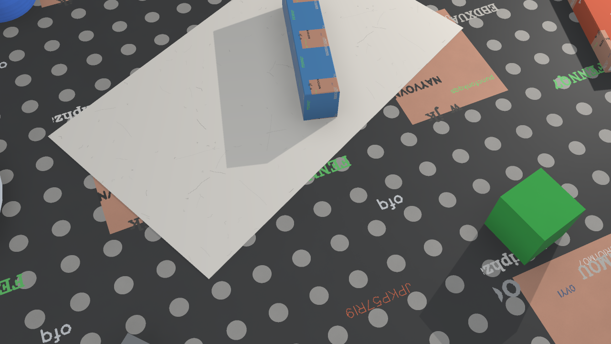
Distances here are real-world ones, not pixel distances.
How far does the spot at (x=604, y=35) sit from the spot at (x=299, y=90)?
0.371 metres
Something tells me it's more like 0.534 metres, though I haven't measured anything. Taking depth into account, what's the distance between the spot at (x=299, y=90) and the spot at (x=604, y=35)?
0.371 metres
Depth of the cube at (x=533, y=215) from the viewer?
0.555 metres
